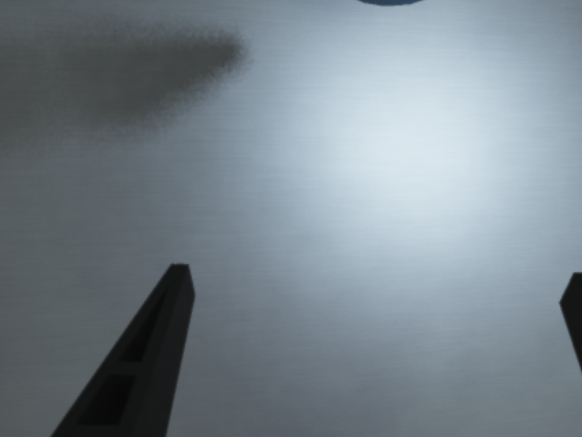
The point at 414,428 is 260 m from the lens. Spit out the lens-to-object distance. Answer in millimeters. I think there's been a mix-up: it looks like 257 millimeters, not 260 m.
